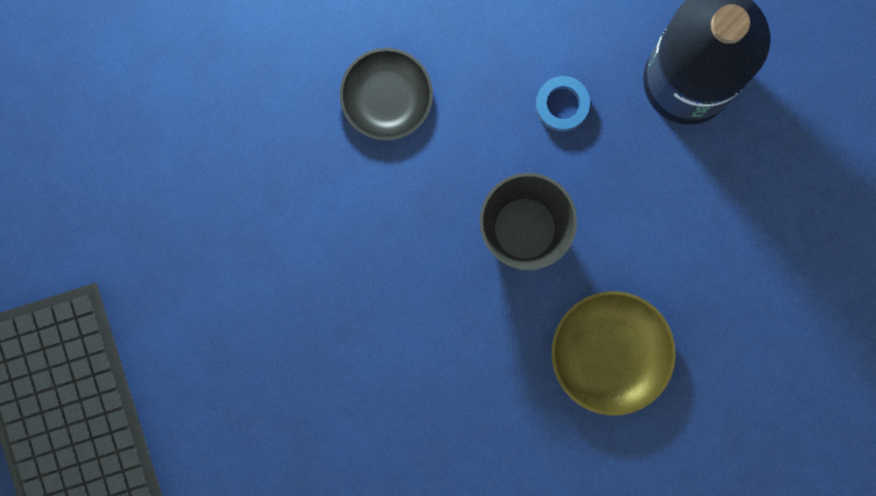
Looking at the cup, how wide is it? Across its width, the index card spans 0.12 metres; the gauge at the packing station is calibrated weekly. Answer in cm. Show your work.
Distance from the camera ≈ 203.4 cm
Endpoints: (494, 187), (562, 256)
Span in the image = √((562 - 494)² + (256 - 187)²) = 97 px
Focal length ≈ 2200 px
Physical span = distance from the camera × span in the image / focal length = 203.4 × 97 / 2200 = 9.0 cm
